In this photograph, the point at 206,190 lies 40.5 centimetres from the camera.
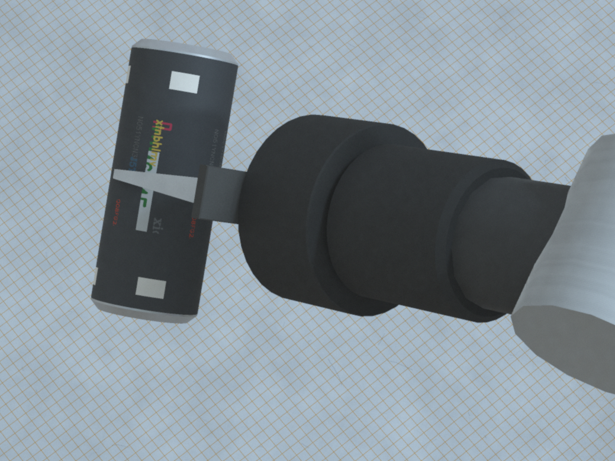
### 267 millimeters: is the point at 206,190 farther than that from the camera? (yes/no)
yes

